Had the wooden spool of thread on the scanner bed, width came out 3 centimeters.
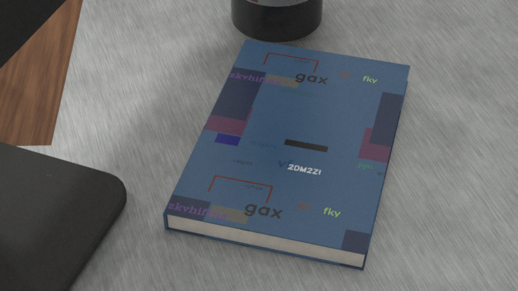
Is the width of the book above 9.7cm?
Yes
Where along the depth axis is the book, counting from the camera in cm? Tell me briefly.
67.7cm, roughly.
